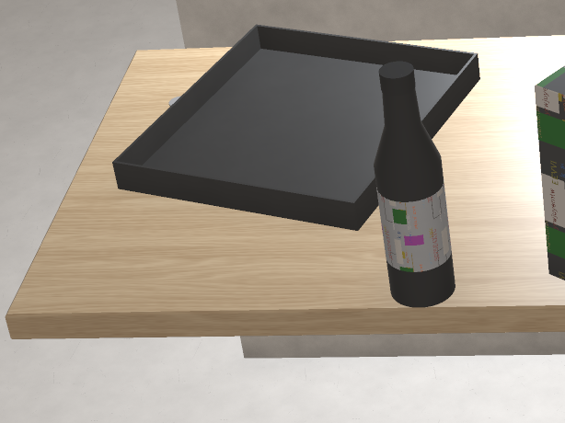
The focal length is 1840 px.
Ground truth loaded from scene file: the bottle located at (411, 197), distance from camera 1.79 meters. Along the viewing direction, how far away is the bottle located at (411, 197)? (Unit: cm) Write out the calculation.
Depth ≈ 179.0 cm, as given
Answer: 179.0 cm
